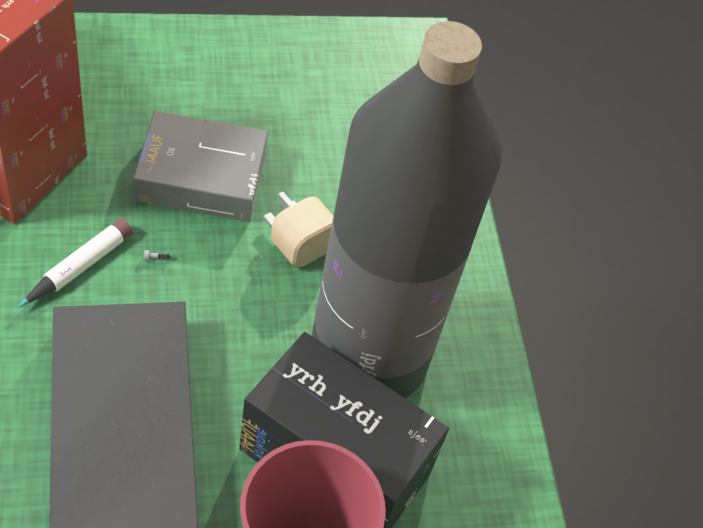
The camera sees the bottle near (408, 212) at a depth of 64.2 centimetres.
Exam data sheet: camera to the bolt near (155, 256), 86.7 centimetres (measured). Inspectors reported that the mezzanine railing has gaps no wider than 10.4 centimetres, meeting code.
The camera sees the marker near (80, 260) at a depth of 84.6 centimetres.
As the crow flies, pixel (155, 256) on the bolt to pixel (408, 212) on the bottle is 28.7 centimetres.
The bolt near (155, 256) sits 86.7 centimetres from the camera.
